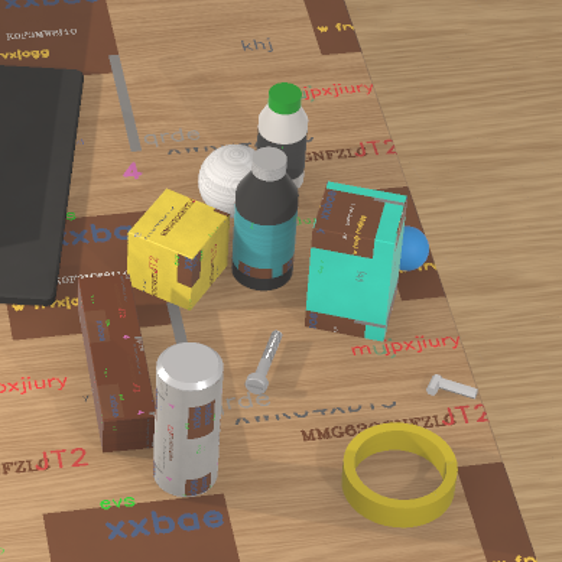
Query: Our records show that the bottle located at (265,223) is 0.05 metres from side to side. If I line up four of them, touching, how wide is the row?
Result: That would be 0.2 metres.
